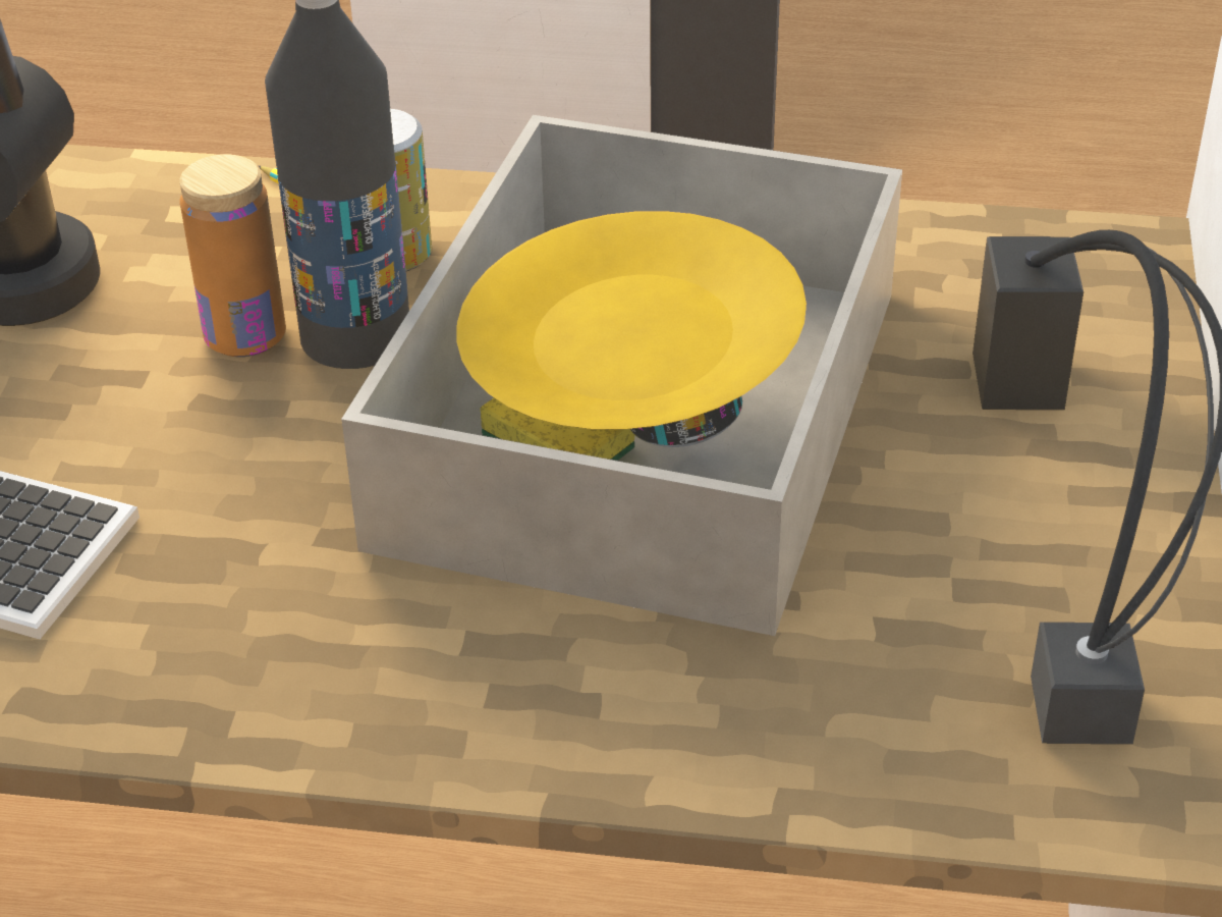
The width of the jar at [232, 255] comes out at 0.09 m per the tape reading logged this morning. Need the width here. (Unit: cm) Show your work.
Physical size ≈ 9.0 cm (given)
No estimate is needed, so the answer is 9.0 cm.
